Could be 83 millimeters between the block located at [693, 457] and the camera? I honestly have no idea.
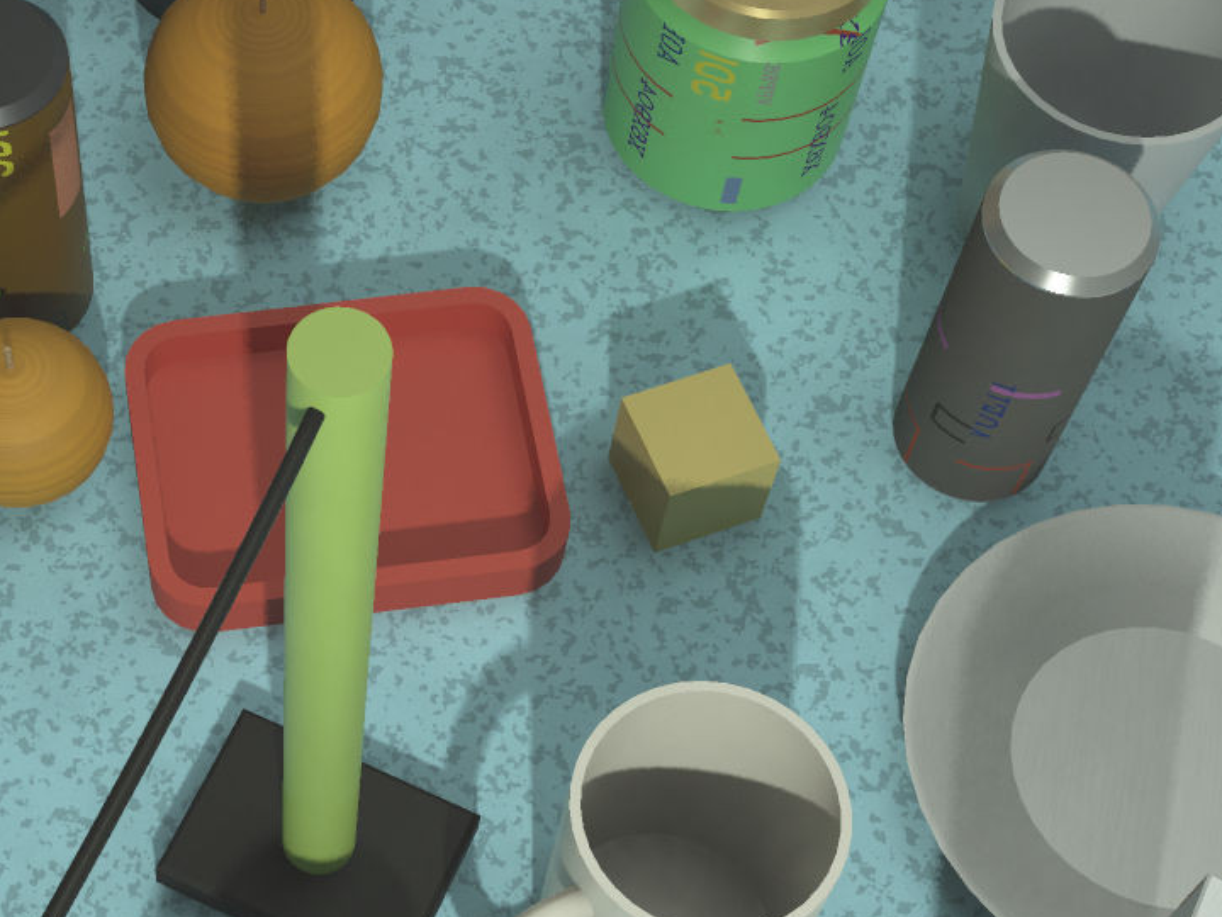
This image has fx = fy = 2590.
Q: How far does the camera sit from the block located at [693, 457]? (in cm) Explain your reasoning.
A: True span ≈ 5.2 cm
Opposite edges: (619, 481), (766, 433)
Apparent span = √((766 - 619)² + (481 - 433)²) = 155 px
Depth = focal length × true span / apparent span = 2590 × 5.2 / 155 = 86.9 cm
